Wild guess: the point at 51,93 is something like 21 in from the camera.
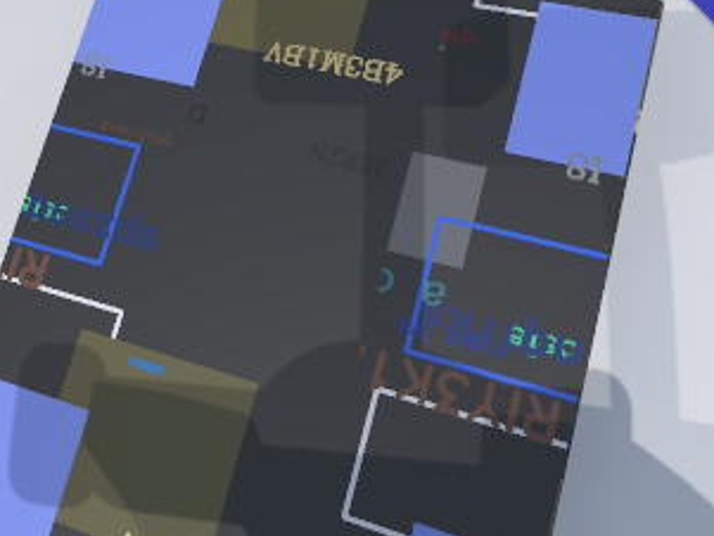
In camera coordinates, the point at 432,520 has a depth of 9 in.
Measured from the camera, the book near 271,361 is 9 in away.
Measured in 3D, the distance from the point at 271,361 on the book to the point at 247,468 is 1 in.
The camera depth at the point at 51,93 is 10 in.
